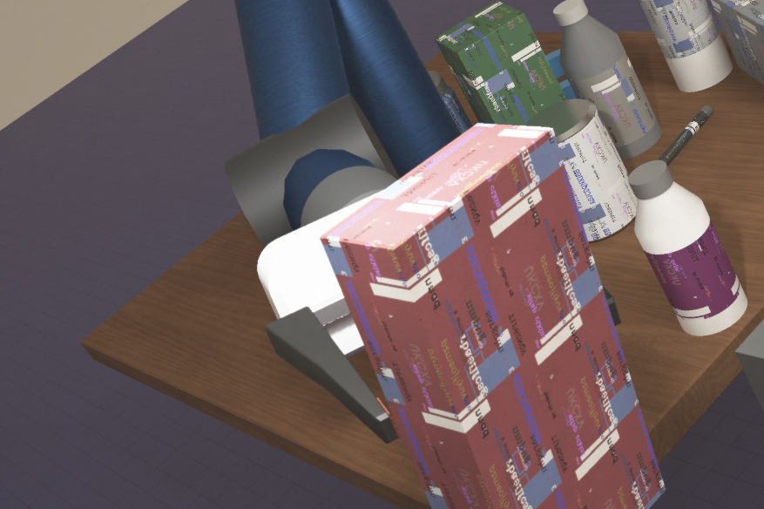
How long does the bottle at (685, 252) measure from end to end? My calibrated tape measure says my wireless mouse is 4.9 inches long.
Roughly 5.4 inches.
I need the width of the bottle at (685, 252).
Maybe 2.1 inches.
